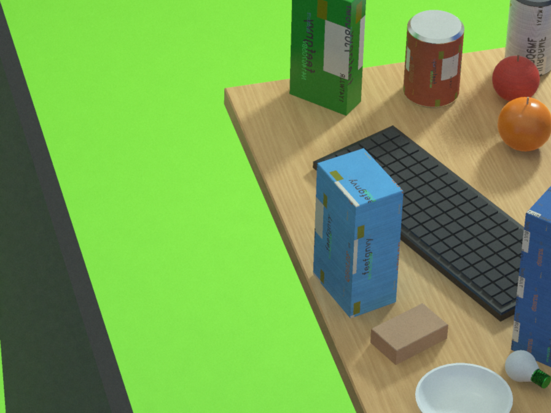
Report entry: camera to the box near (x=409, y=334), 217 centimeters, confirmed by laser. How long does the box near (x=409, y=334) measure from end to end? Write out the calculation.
Depth = 217.0 cm (from the question)
Endpoints: (378, 349), (440, 318)
Apparent size = √((440 - 378)² + (349 - 318)²) = 69 px
Focal length ≈ 2310 px
Physical size = depth × apparent size / focal length = 217.0 × 69 / 2310 = 6.5 cm
